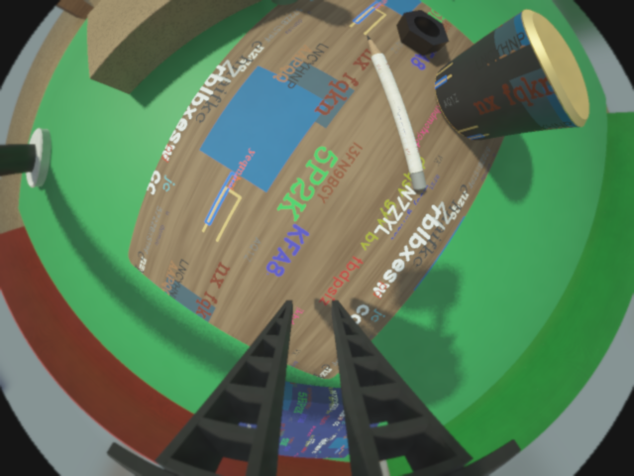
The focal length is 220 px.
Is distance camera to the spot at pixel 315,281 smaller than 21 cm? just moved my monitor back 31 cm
yes
